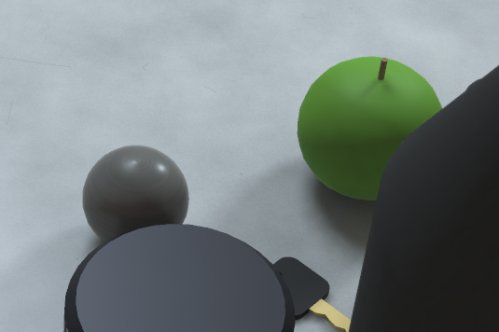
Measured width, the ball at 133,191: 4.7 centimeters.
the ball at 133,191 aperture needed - 4.7 centimeters
